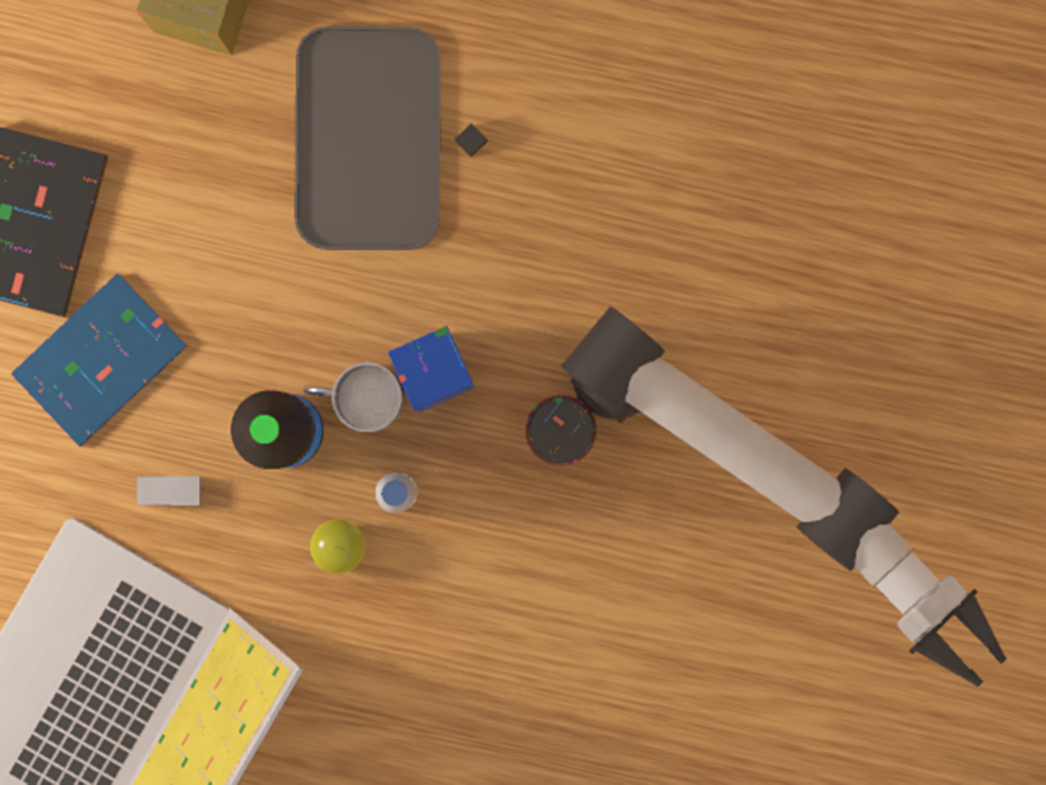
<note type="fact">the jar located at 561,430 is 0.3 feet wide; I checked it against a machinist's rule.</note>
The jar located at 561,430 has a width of 0.3 feet.
